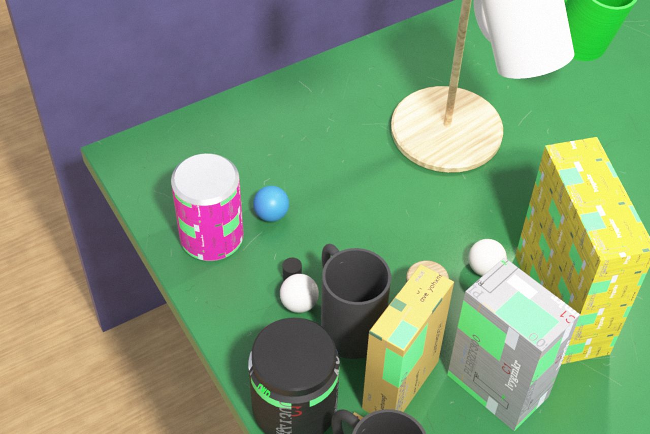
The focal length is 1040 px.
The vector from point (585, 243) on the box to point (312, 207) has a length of 36.6cm.
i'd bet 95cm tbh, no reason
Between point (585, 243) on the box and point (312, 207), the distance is 36.6cm.
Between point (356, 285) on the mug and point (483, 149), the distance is 27.9cm.
